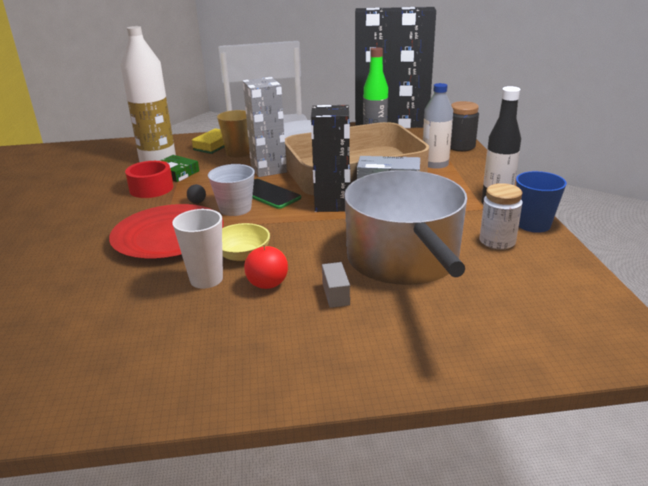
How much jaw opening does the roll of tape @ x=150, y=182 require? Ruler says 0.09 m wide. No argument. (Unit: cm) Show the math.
Real size = 9.0 cm (from the question)
So the width is 9.0 cm.
